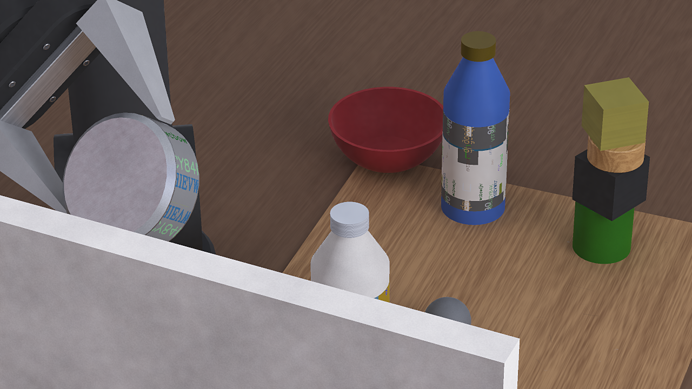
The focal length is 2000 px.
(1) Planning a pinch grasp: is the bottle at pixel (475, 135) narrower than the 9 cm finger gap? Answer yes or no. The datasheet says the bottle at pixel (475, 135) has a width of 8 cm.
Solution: Yes
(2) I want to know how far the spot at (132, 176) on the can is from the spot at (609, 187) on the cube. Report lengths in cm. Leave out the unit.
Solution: 81
